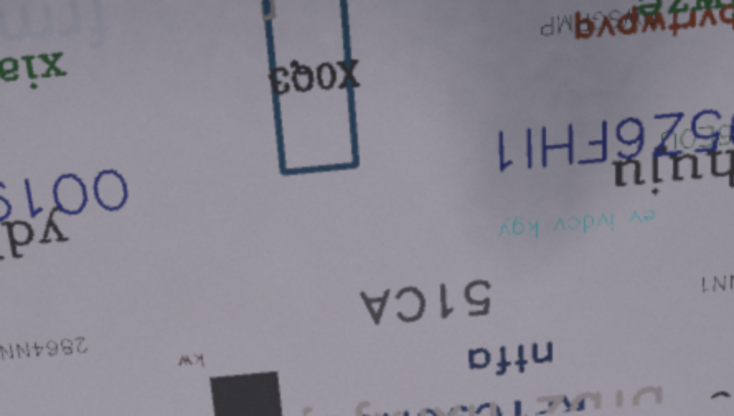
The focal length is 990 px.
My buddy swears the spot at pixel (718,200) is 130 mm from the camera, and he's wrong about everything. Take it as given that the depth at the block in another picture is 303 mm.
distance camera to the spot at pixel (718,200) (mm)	173
